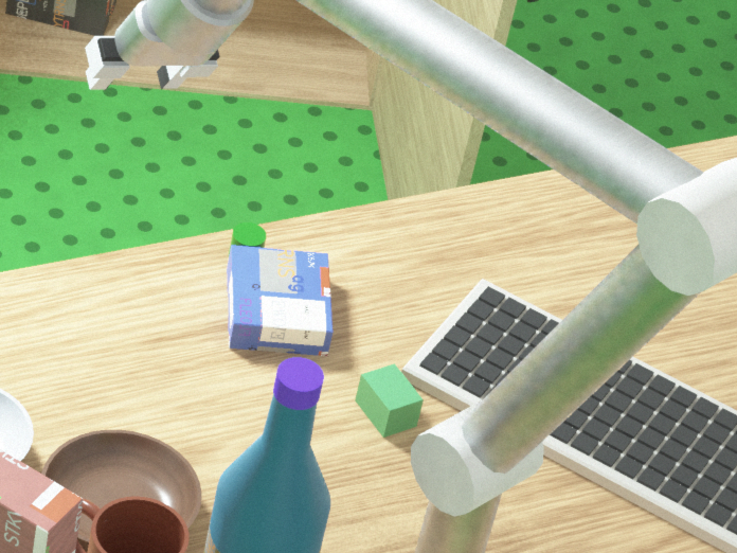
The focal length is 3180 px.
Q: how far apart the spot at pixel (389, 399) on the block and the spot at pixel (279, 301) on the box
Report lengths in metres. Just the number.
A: 0.13
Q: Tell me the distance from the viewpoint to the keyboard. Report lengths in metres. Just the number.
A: 2.42
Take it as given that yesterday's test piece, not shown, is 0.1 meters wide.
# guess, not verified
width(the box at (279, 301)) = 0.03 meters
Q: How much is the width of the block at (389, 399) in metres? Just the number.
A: 0.04
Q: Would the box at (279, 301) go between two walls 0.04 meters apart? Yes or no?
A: no
